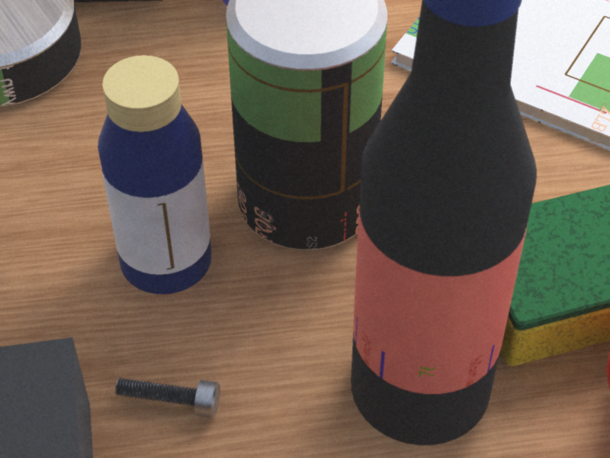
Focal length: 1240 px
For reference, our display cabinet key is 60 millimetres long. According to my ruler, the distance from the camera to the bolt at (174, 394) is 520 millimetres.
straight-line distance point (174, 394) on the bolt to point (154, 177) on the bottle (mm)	92
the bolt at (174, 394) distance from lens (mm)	520
